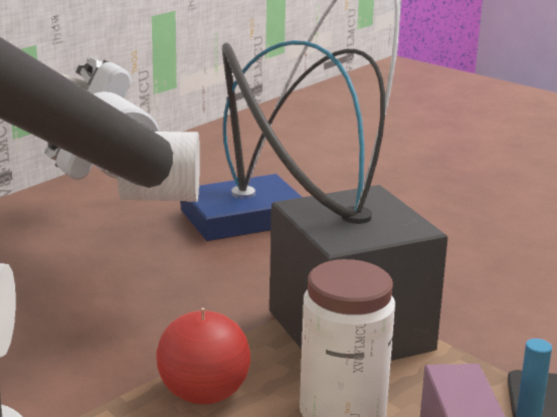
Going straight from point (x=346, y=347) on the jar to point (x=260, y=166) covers 58cm.
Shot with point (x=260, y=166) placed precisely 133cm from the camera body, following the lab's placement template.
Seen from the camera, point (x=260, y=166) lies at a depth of 133cm.
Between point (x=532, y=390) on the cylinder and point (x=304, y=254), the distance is 22cm.
